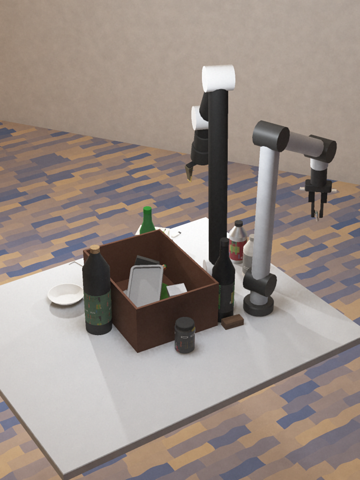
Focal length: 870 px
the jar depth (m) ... 2.71
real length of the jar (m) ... 0.12
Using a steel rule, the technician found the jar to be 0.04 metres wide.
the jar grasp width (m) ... 0.04
